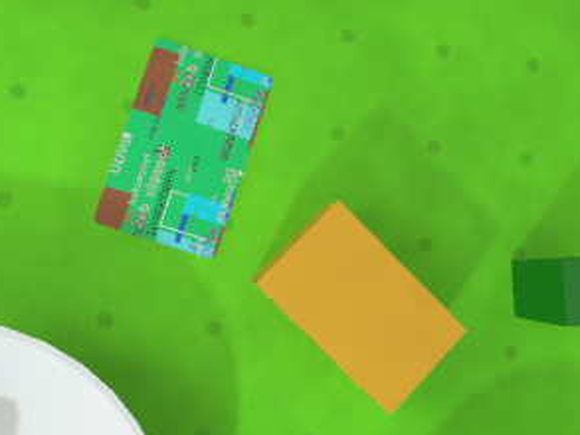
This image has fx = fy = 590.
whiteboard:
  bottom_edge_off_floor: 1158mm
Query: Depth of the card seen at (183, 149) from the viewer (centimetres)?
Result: Approx. 26.1 cm
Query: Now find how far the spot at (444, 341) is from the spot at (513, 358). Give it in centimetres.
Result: Approx. 5.8 cm
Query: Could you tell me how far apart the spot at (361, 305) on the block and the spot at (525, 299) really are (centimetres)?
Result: Approx. 8.4 cm
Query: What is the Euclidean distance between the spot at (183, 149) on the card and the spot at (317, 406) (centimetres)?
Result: Approx. 12.8 cm
